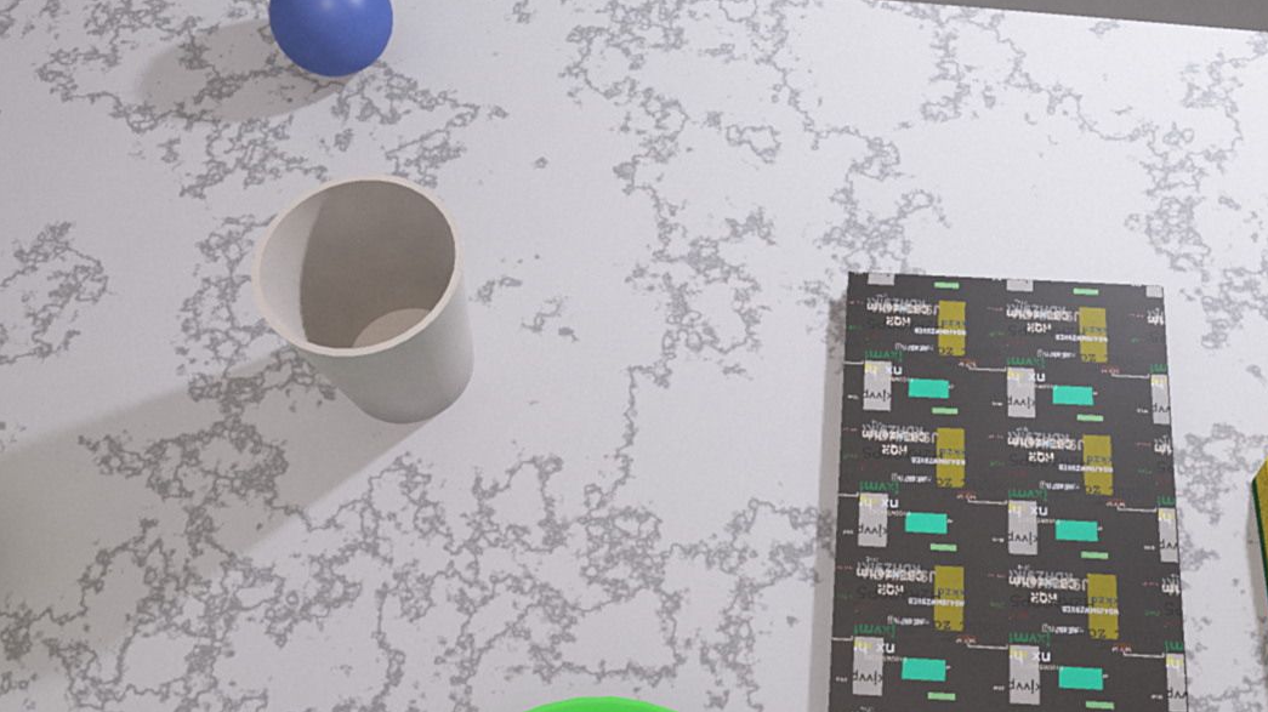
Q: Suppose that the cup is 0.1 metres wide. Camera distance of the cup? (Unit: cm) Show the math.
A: Physical span = 10.0 cm (given)
Endpoints: (290, 203), (473, 371)
Span in pixels = √((473 - 290)² + (371 - 203)²) = 248 px
Focal length ≈ 1560 px
Depth = focal length × physical span / span in pixels = 1560 × 10.0 / 248 = 62.9 cm
